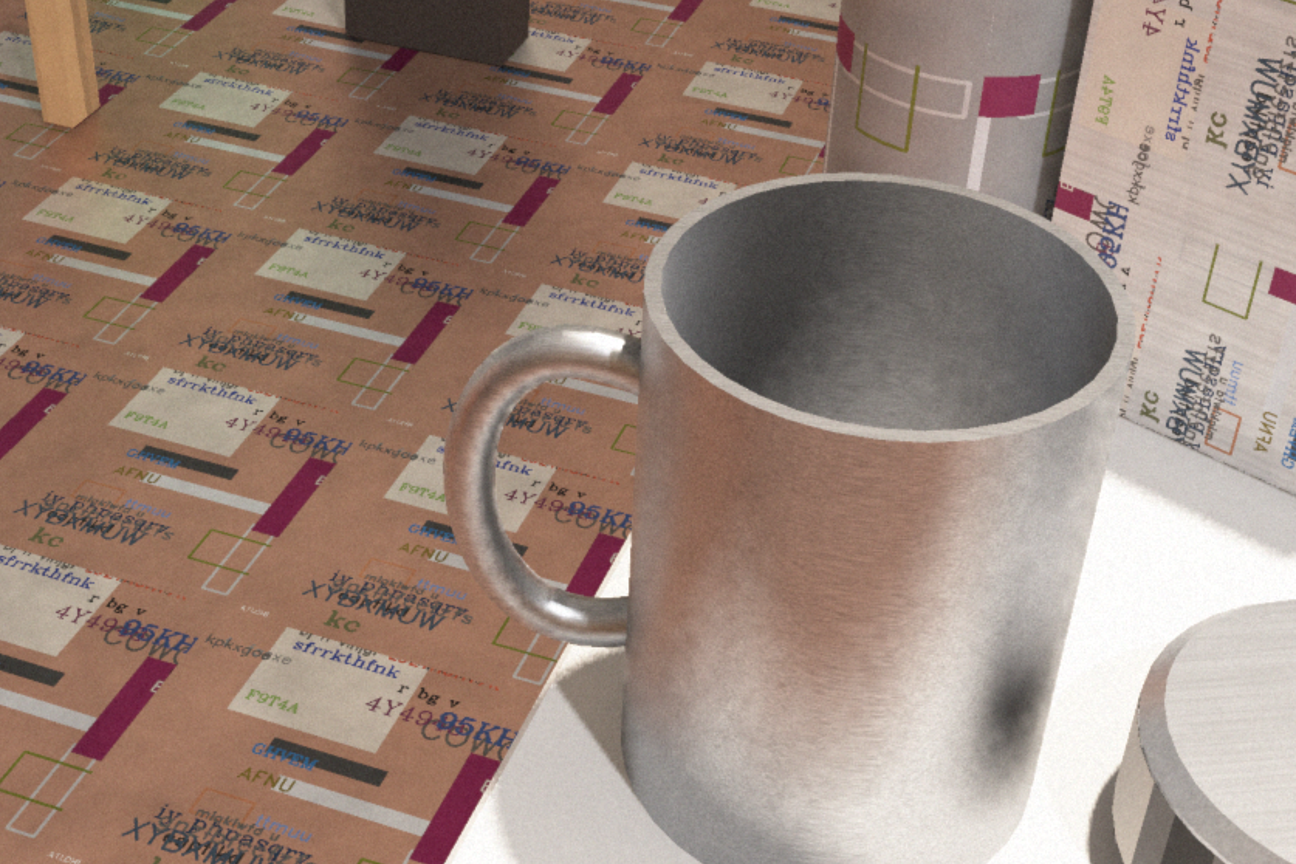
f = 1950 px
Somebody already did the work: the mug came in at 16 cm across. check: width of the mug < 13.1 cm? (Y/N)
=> N.
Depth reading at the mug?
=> It's 43.1 cm away.
